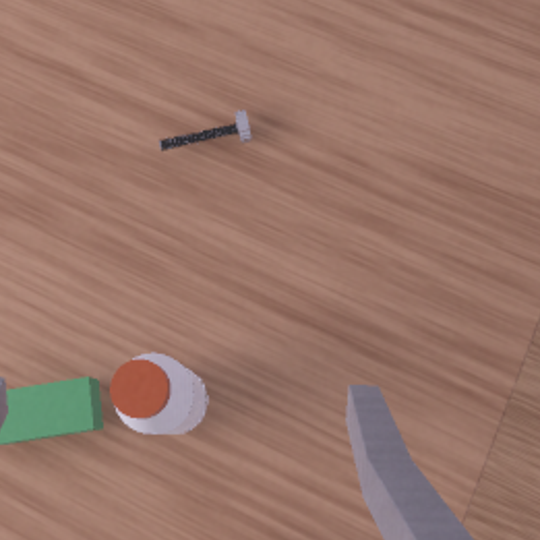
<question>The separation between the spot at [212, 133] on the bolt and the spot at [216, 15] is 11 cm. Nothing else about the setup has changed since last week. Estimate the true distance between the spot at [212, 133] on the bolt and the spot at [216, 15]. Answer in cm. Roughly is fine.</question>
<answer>11</answer>
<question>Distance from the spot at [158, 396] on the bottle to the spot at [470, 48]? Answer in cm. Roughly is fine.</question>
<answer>37</answer>
